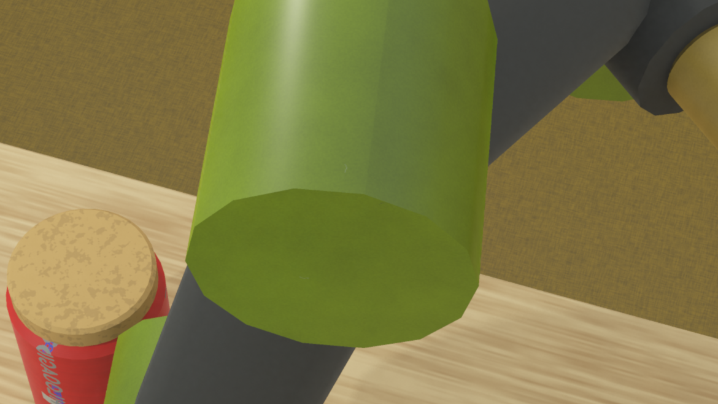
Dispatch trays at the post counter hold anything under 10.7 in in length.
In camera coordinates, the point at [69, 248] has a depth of 34.1 in.
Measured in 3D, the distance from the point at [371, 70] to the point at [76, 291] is 13.5 in.
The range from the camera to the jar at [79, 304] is 33.4 in.
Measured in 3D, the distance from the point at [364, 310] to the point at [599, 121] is 63.2 in.
